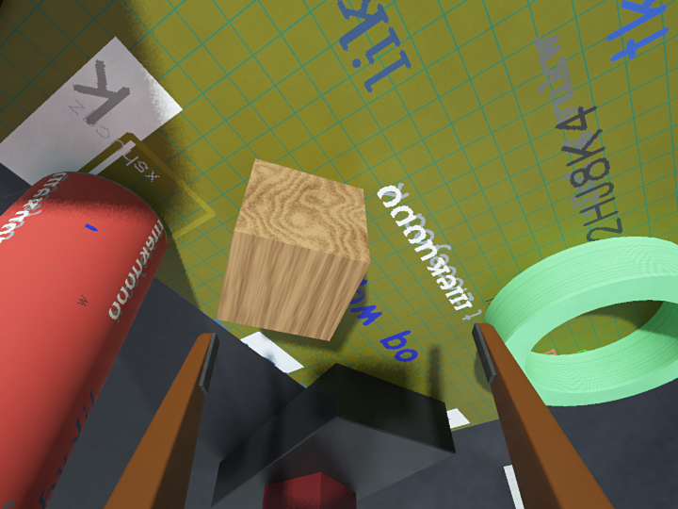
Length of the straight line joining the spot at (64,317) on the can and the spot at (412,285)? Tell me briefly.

Around 0.139 metres.

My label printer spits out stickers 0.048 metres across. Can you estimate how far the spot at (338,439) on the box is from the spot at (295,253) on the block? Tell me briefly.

Approximately 0.153 metres.

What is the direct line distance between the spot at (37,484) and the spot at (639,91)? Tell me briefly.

~0.205 metres

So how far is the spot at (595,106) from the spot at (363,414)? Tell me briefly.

Just about 0.181 metres.

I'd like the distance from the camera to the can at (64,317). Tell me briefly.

The camera is 0.11 metres from the can at (64,317).

